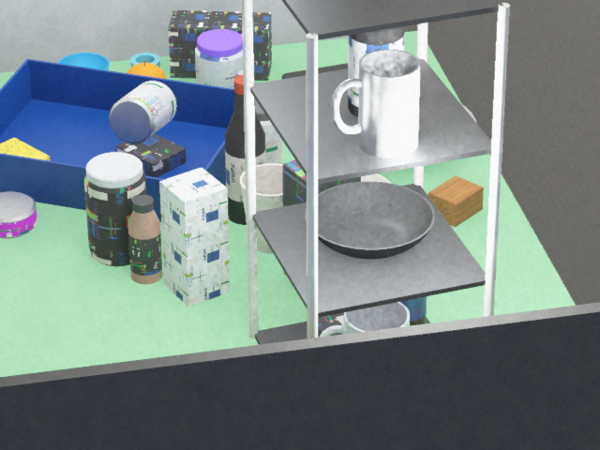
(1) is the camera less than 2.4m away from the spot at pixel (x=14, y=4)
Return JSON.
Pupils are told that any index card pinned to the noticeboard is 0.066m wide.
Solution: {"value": false}
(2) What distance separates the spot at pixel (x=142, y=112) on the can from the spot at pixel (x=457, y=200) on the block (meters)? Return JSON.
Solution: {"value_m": 0.5}
